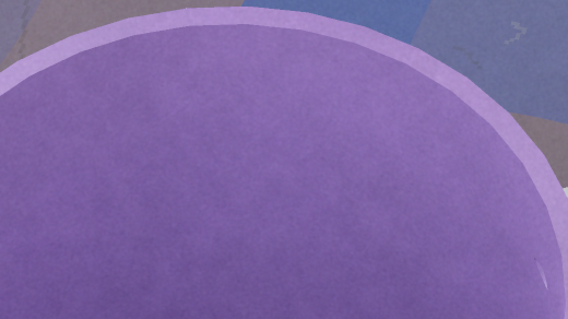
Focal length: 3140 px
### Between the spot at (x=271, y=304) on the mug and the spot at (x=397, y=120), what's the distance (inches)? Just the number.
2.2

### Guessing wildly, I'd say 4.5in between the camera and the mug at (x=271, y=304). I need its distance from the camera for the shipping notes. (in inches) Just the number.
18.1

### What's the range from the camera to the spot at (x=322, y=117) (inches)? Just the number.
16.6

